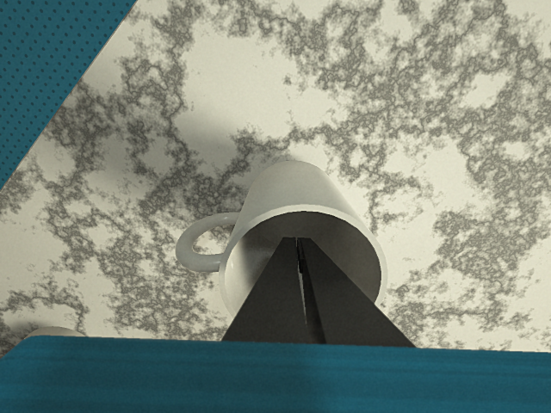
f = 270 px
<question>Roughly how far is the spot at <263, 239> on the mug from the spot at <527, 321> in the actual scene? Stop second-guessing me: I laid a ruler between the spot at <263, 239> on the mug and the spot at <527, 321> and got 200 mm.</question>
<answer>200 mm</answer>
